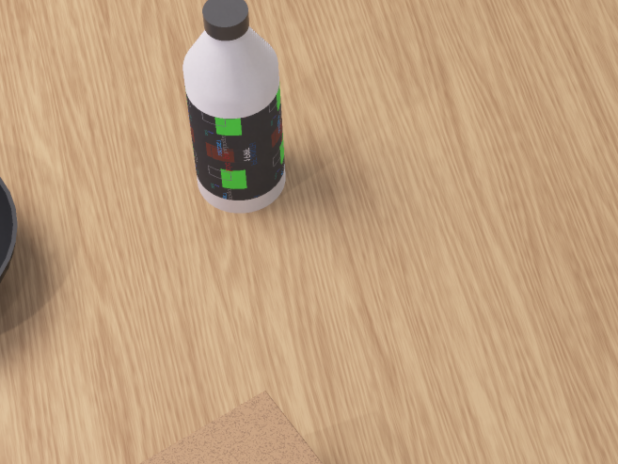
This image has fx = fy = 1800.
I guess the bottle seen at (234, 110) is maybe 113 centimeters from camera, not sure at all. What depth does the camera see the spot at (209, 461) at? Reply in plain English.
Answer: About 110 centimeters from the camera.
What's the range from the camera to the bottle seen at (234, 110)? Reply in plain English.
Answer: Estimated at 122 centimeters.
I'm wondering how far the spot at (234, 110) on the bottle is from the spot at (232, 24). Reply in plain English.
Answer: Around 7 centimeters, point to point.
